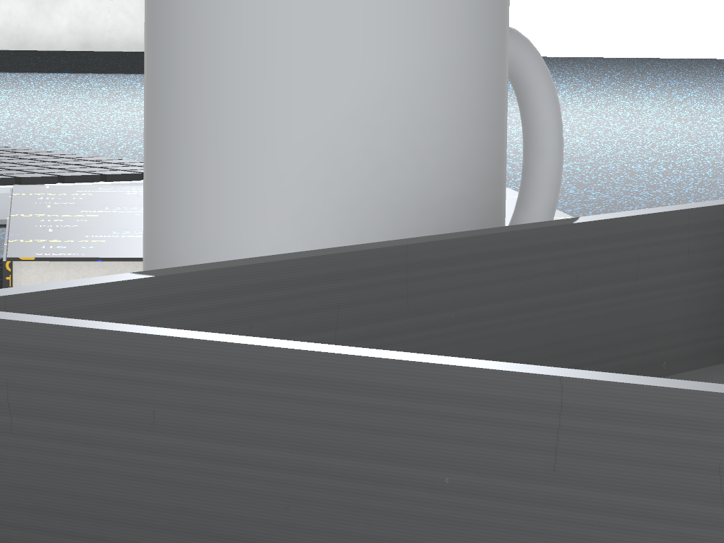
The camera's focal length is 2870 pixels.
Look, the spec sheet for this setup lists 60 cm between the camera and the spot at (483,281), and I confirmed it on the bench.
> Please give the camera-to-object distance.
60 cm
